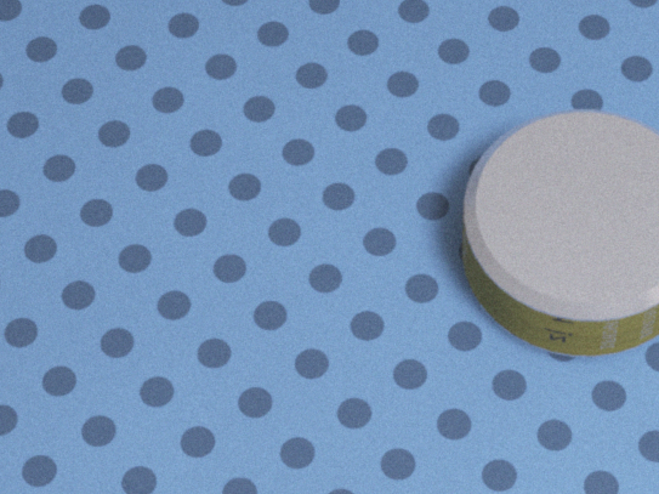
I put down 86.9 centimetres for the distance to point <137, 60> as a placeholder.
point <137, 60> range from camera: 84.5 centimetres
